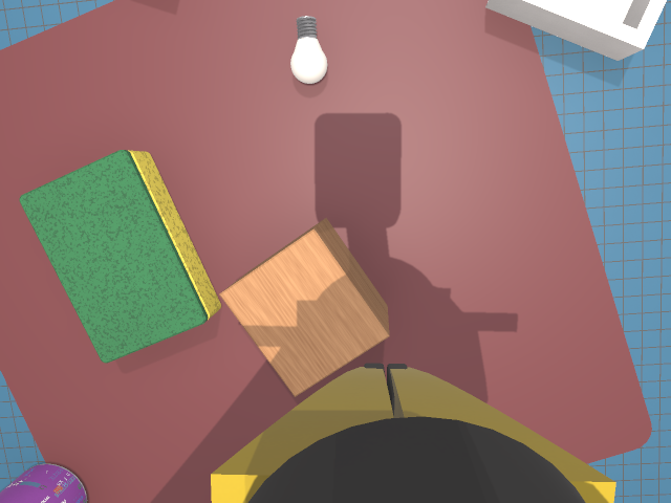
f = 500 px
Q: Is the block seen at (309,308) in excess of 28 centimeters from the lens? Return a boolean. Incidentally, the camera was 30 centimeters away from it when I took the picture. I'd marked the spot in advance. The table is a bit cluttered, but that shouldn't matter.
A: true
